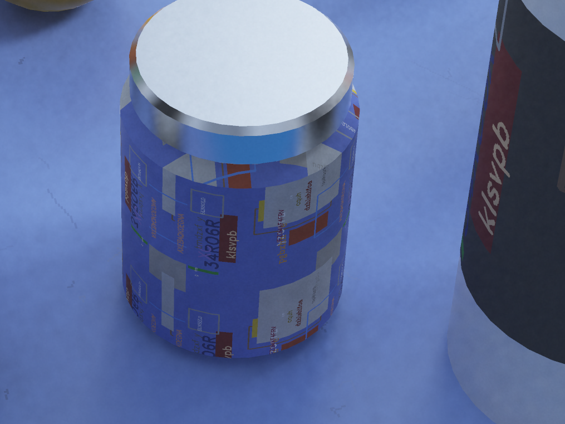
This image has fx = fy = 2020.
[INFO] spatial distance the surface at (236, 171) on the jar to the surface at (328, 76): 39 millimeters
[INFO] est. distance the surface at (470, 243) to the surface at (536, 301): 33 millimeters
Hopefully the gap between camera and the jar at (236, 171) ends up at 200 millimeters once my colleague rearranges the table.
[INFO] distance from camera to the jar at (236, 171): 585 millimeters
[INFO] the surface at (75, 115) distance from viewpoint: 724 millimeters
